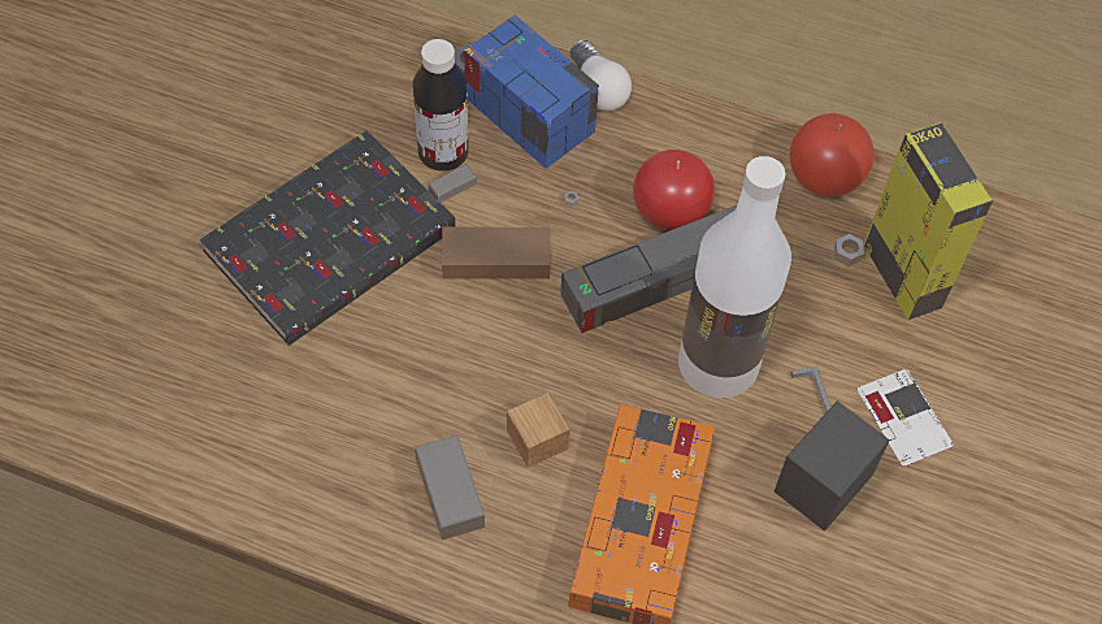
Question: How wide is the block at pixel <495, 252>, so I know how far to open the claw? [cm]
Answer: Around 5 centimetres

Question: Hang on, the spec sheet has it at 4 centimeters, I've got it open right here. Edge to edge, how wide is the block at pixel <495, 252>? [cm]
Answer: 4 centimetres

